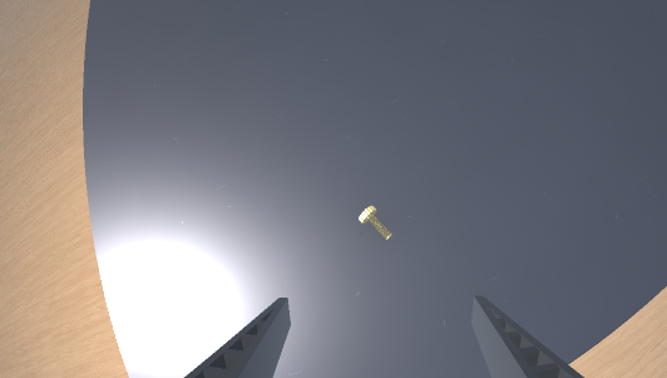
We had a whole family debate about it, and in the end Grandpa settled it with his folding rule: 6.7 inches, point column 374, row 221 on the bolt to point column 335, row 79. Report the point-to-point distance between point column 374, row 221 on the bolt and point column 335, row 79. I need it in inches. 6.7 inches.
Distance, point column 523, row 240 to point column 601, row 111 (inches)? 7.1 inches.
